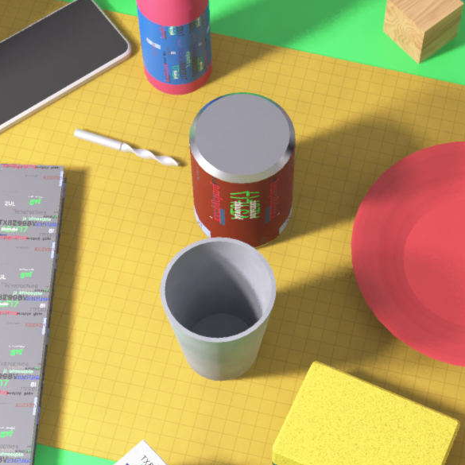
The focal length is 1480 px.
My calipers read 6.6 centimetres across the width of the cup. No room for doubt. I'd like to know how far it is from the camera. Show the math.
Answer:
Real size: about 6.6 cm (from the question)
Opposite edges: (161, 288), (266, 324)
Size in the image = sqrt((266 - 161)^2 + (324 - 288)^2) = 111 px
Depth = focal length * real size / size in the image = 1480 * 6.6 / 111 = 88.0 cm
